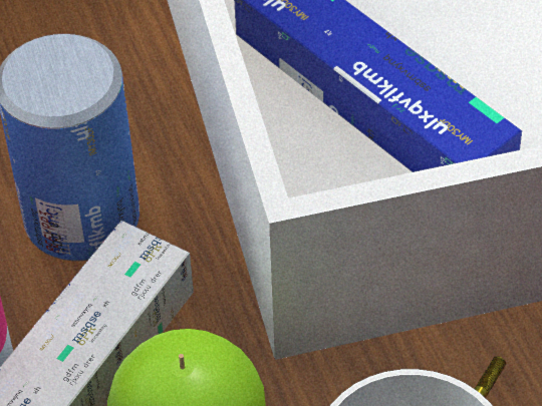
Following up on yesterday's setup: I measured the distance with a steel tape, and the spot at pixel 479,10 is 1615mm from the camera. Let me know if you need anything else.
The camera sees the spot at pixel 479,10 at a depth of 1615mm.
